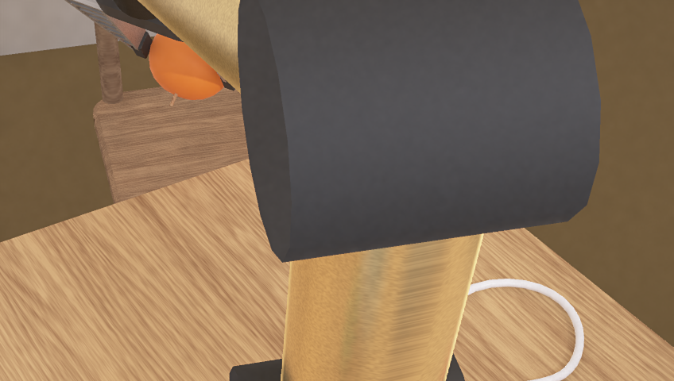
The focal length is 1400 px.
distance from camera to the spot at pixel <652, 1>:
122.7 in.
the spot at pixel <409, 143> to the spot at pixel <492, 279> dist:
22.9 in.
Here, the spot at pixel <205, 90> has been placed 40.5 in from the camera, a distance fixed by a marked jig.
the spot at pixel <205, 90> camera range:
40.5 in.
